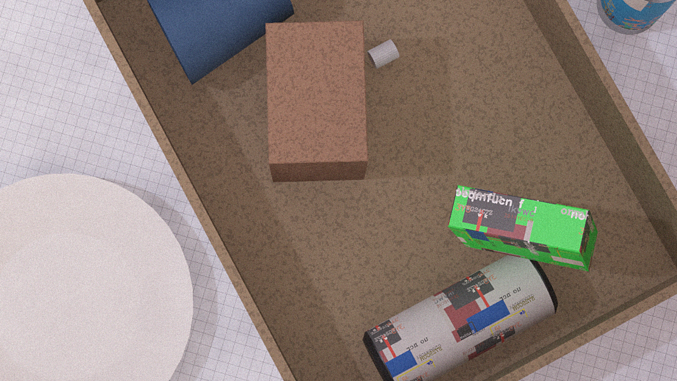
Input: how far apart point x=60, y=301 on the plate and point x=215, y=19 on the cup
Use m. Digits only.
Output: 0.237
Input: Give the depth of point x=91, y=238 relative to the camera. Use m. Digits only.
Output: 0.981
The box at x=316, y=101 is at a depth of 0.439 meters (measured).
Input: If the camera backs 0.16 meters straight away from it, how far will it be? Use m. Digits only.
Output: 0.599
